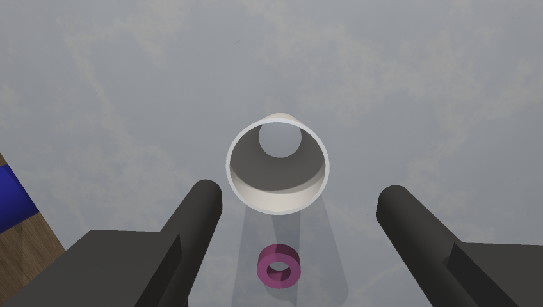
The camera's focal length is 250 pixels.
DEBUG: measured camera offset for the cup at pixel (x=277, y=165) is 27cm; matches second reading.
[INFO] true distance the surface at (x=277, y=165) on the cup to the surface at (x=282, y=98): 7.4cm.
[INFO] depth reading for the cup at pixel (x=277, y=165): 27cm.
